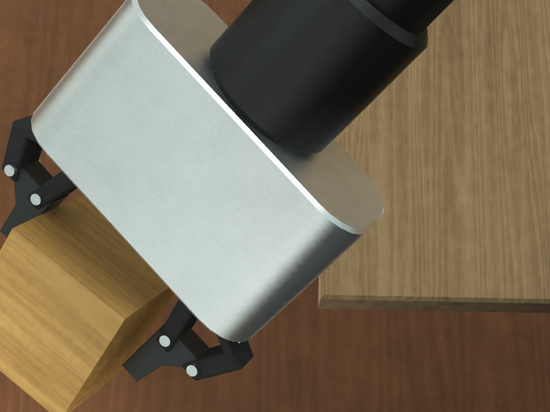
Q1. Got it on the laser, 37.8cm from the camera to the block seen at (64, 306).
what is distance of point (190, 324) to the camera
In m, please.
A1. 0.392

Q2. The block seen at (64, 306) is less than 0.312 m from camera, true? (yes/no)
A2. no

